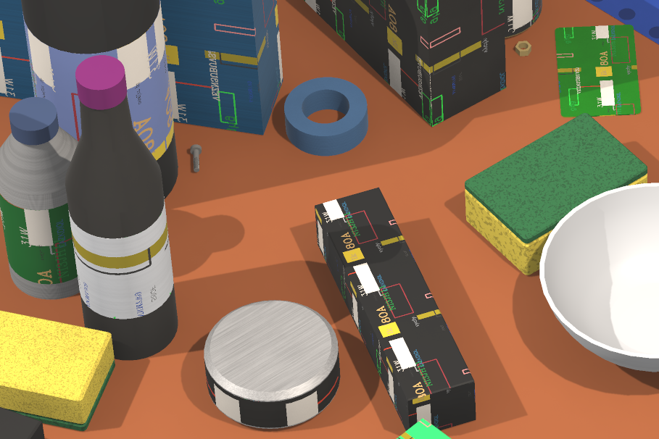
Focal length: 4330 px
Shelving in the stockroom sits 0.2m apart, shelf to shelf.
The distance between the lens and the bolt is 2.9m.
